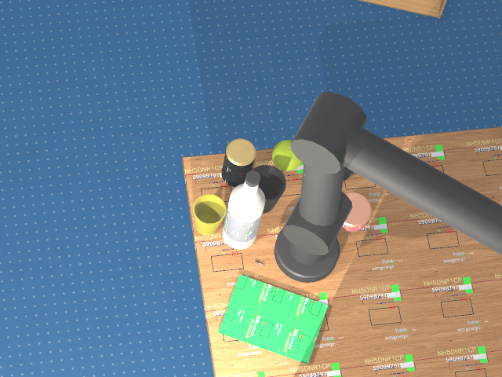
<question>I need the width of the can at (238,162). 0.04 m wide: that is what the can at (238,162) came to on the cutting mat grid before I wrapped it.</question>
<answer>0.04 m</answer>
